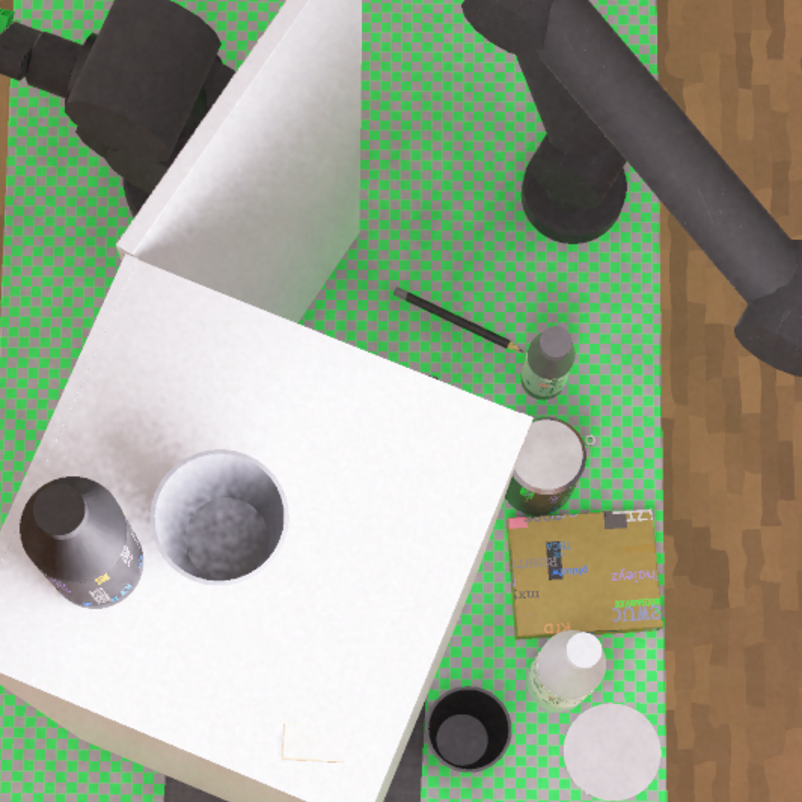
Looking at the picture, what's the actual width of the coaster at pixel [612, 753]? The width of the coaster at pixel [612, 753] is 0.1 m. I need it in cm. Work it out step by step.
Real size = 10.0 cm (as stated)
Answer: 10.0 cm
